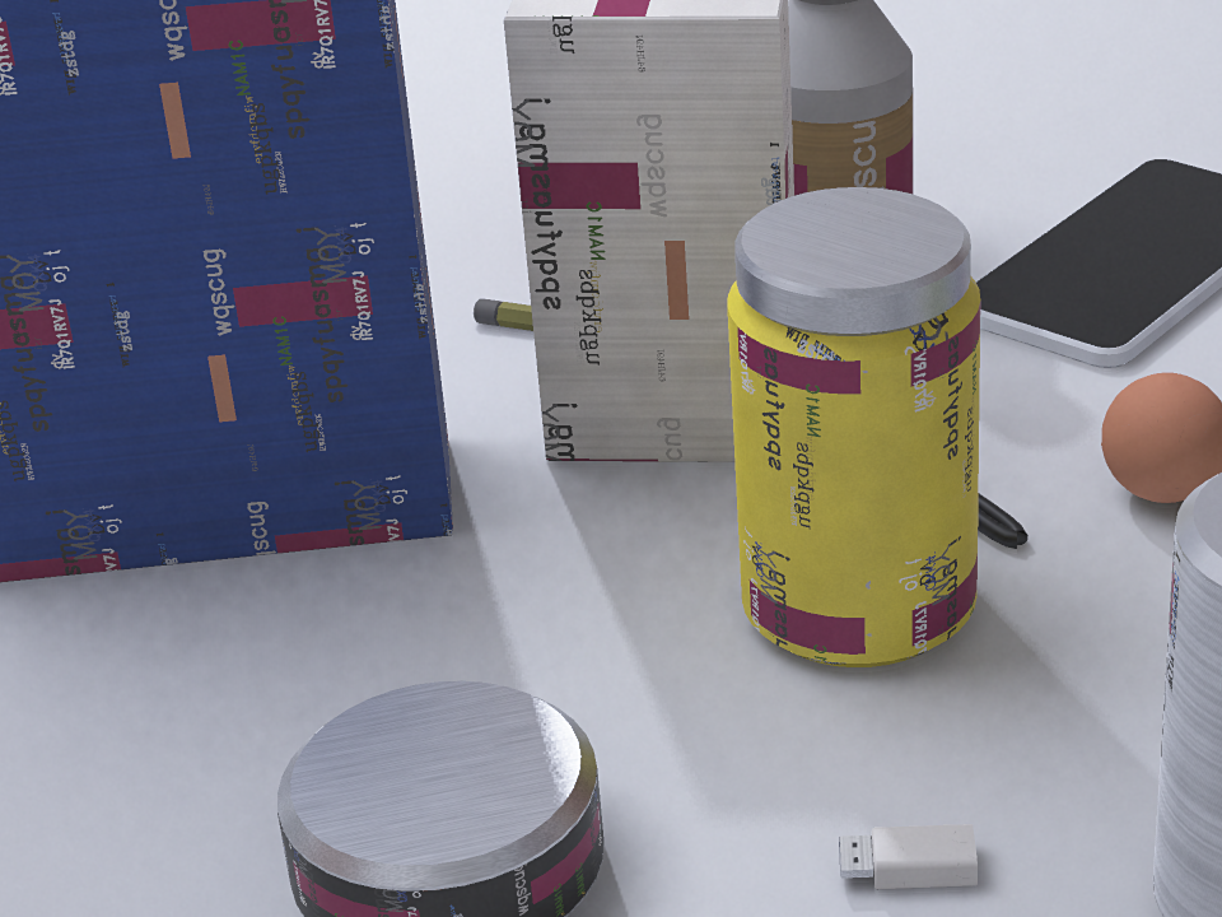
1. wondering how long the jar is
142mm
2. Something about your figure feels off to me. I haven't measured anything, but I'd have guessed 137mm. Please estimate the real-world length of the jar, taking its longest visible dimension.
142mm
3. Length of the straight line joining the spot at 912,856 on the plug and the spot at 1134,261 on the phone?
354mm
